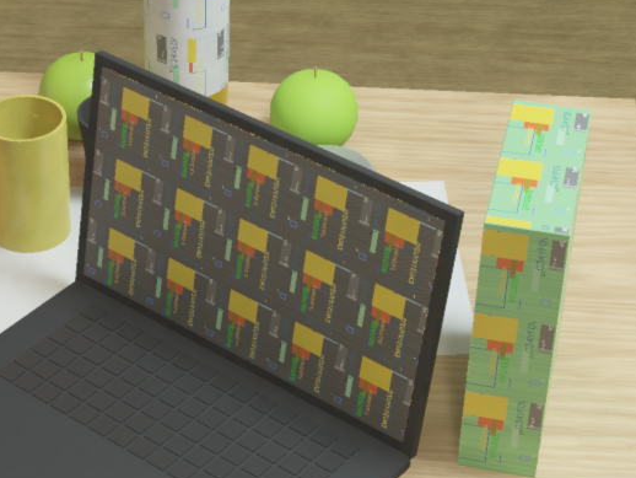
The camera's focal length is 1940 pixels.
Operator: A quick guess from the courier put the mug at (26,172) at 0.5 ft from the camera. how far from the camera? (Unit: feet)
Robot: 5.1 ft
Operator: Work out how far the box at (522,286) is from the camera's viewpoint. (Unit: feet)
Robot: 4.3 ft
